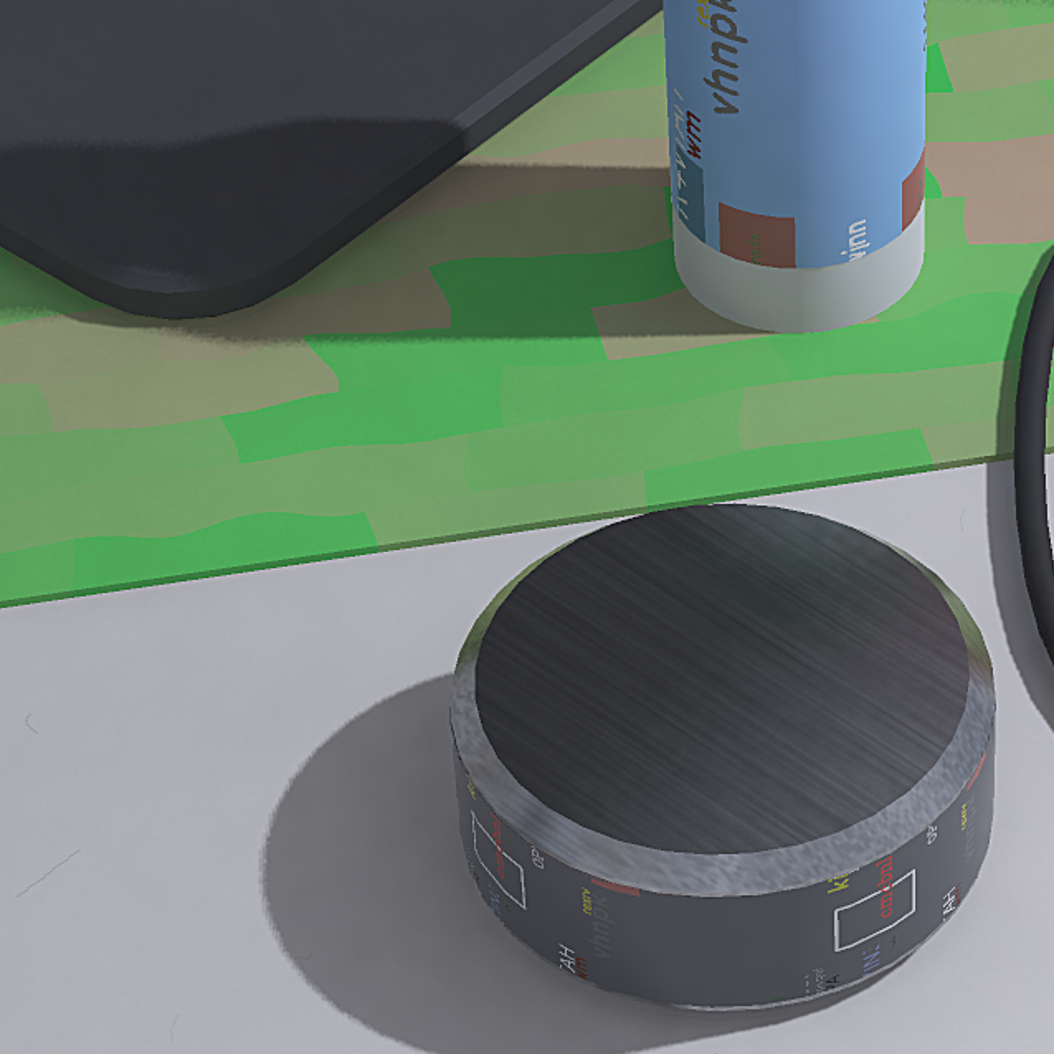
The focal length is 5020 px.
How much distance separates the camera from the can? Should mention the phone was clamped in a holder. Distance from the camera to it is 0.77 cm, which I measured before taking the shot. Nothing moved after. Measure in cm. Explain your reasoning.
0.77 cm can't be right, so I'll go by the picture.
Real size ≈ 8.3 cm
Opposite edges: (455, 757), (993, 757)
Size in pixels = 993 − 455 = 538 px
Depth = focal length × real size ÷ size in pixels = 5020 × 8.3 ÷ 538 = 77.4 cm
